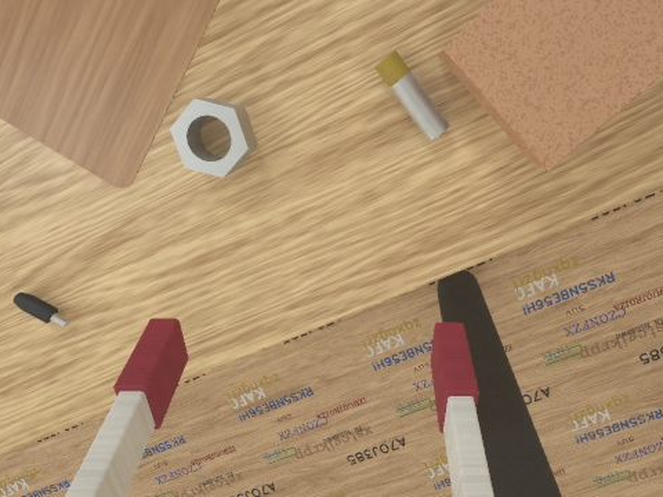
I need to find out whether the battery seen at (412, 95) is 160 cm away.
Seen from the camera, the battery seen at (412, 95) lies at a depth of 27 cm.
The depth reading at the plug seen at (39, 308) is 34.5 cm.
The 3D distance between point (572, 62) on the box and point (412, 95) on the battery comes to 8 cm.
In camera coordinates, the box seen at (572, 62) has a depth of 22.9 cm.
